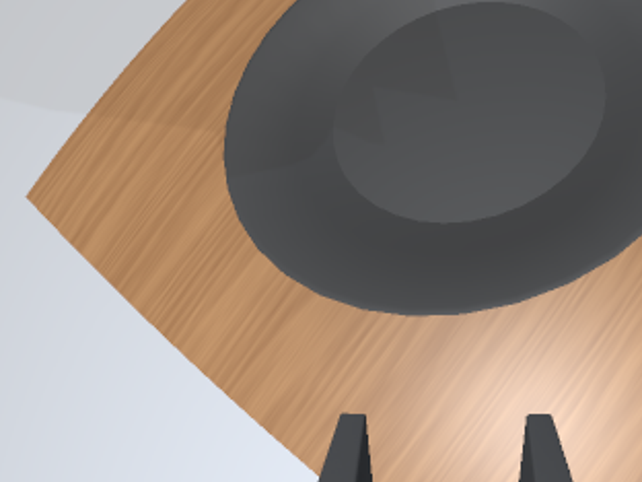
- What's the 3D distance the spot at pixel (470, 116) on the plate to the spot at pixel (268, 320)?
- They're about 11.9 cm apart.
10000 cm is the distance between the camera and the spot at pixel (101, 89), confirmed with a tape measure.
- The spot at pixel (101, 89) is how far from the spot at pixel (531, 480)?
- I'd say 37.6 cm.
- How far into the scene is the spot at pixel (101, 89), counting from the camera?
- Roughly 41 cm. The 10000 cm figure must have the wrong number or unit.
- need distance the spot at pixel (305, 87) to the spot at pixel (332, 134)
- It comes to 3 cm.
